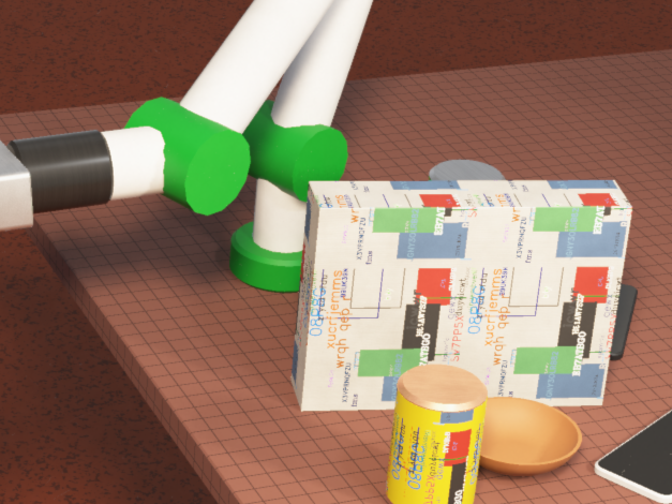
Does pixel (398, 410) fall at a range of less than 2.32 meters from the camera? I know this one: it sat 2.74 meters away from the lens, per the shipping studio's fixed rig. No
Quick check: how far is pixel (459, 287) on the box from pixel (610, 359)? About 0.3 meters
